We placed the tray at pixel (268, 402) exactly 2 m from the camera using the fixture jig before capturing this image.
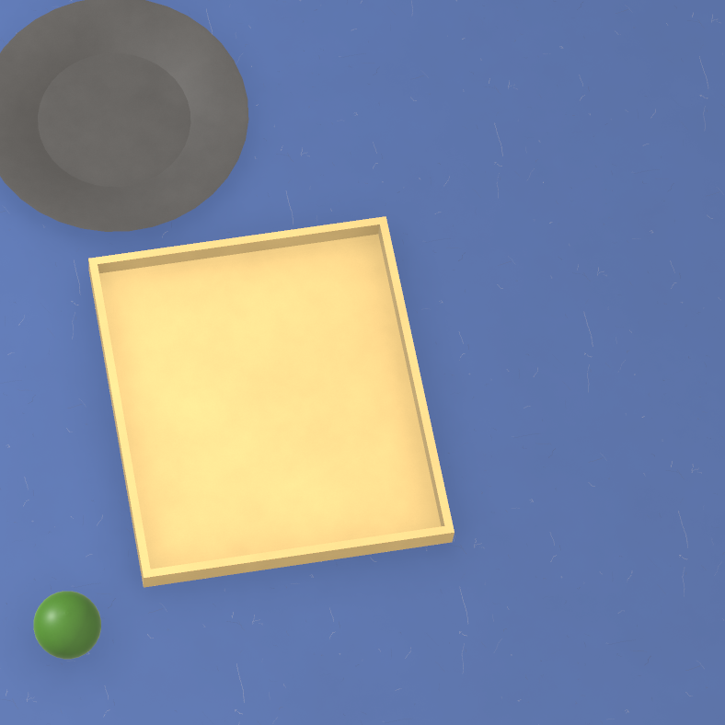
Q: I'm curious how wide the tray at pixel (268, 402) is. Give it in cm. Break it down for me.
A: Depth = 200.0 cm (as stated)
Edges: (116, 426), (420, 374)
Span in pixels = √((420 − 116)² + (426 − 374)²) = 308 px
Focal length ≈ 3320 px
Physical span = depth × span in pixels ÷ focal length = 200.0 × 308 ÷ 3320 = 18.6 cm
